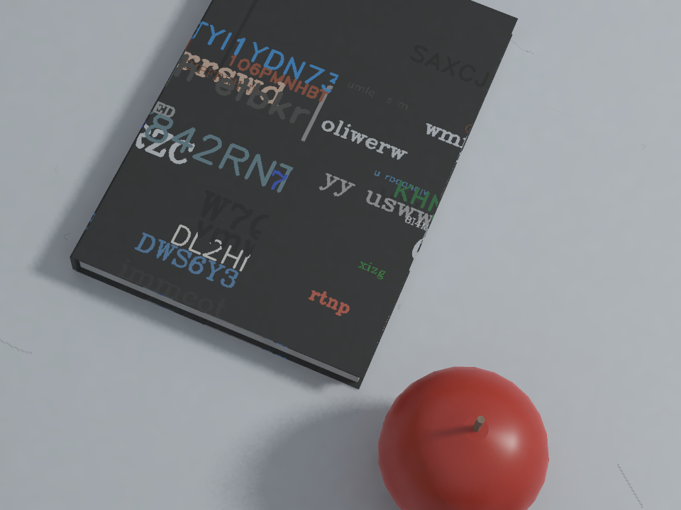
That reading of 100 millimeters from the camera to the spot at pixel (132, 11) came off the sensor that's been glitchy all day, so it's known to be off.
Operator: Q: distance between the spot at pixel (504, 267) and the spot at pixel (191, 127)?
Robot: 136 millimeters
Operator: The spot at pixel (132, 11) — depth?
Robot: 588 millimeters
